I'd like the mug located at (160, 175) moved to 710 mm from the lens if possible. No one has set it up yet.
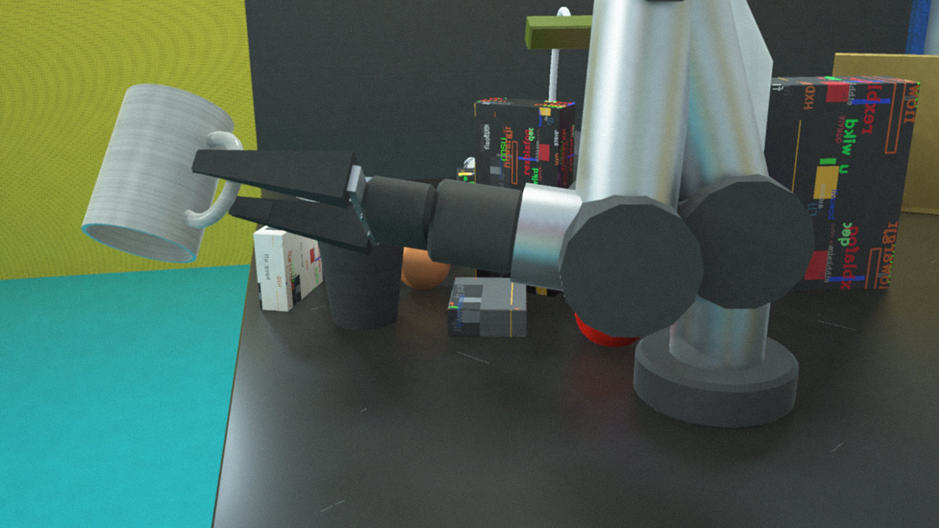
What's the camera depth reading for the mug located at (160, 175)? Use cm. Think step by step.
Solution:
True size ≈ 9.6 cm
Edge pixels: (105, 155), (235, 198)
Apparent size = √((235 − 105)² + (198 − 155)²) = 137 px
Focal length ≈ 860 px
Distance from the camera = focal length × true size ÷ apparent size = 860 × 9.6 ÷ 137 = 60.3 cm
